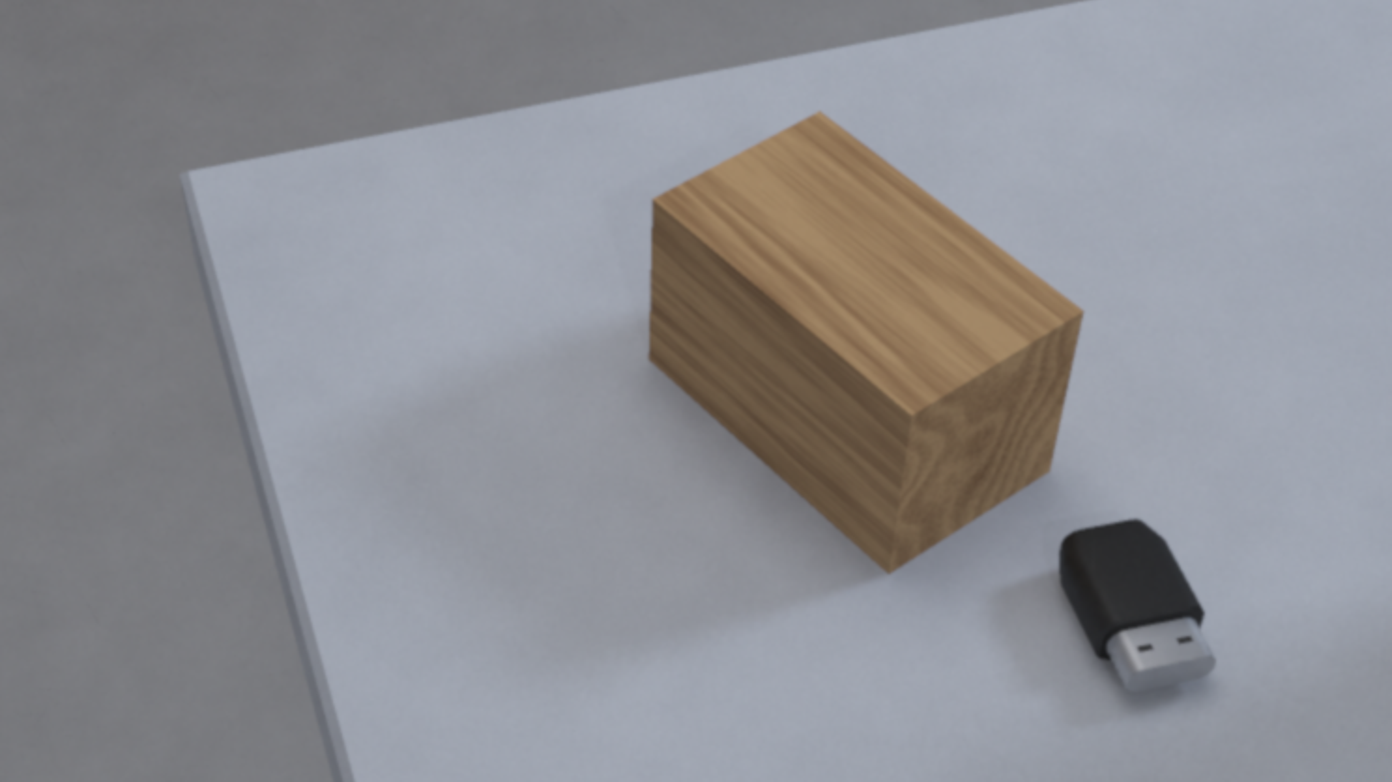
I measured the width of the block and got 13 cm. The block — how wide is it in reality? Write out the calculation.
Actual span = 13.0 cm (as stated)
There's nothing to calculate: the width is 13.0 cm.
